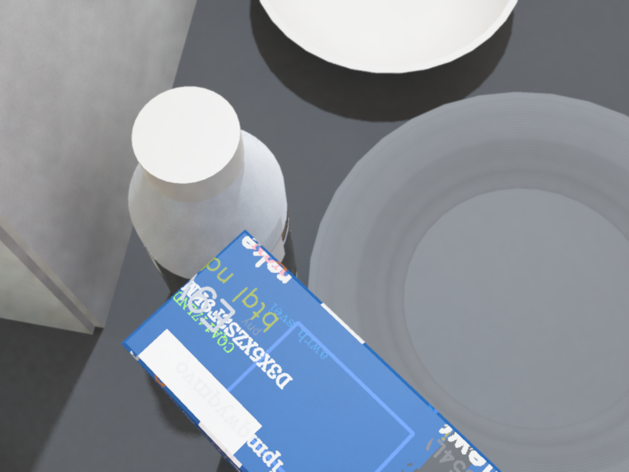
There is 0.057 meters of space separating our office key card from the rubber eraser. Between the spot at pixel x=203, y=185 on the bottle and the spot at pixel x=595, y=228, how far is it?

Estimated: 0.19 meters.

